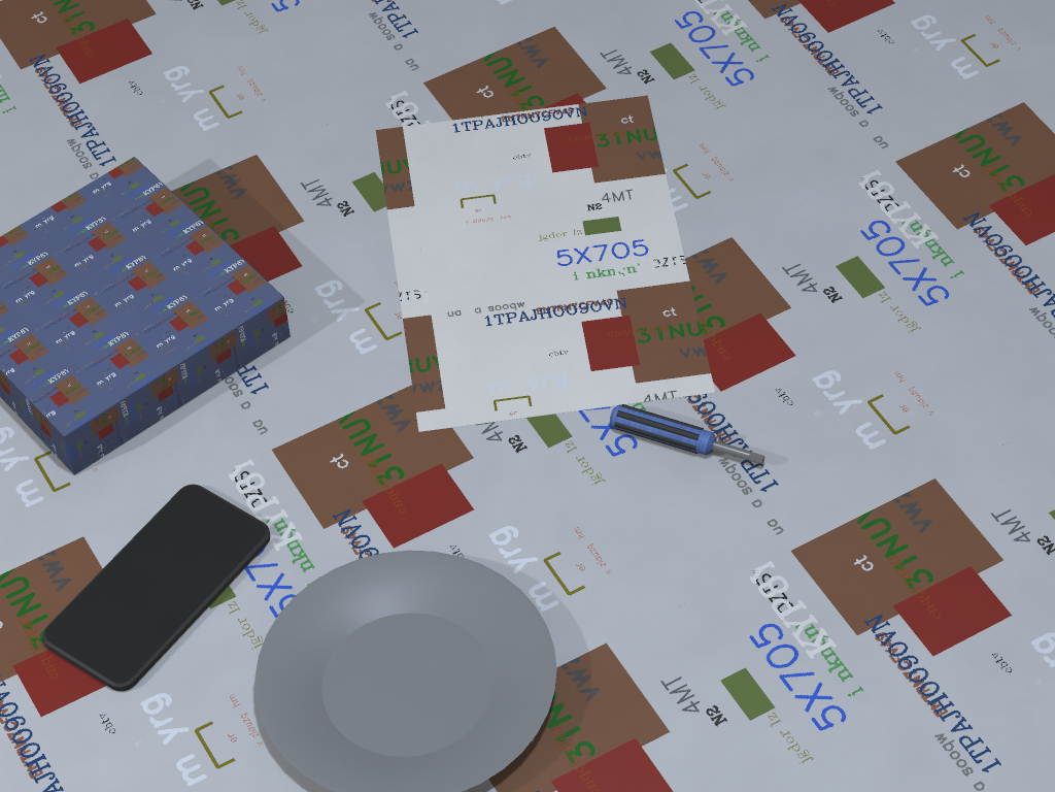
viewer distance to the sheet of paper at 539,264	2.15m
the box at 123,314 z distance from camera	2.07m
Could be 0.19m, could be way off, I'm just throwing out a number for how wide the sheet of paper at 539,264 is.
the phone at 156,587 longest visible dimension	0.16m
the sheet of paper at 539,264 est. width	0.21m
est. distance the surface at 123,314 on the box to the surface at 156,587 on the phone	0.22m
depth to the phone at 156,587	1.97m
